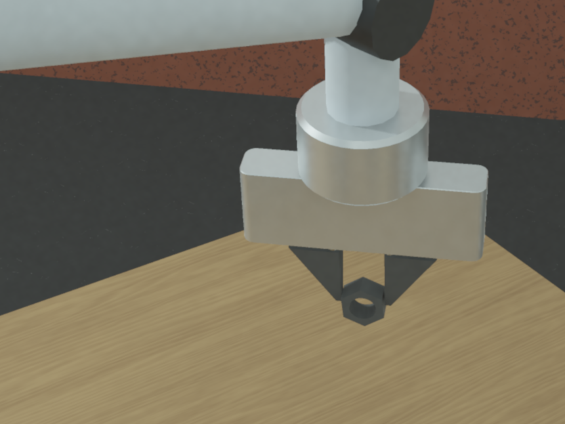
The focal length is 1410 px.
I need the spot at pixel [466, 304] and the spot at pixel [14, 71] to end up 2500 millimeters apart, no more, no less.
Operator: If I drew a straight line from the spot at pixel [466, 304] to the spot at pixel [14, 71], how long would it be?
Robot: 1931 millimeters
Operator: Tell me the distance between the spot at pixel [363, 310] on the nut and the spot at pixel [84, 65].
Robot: 2202 millimeters
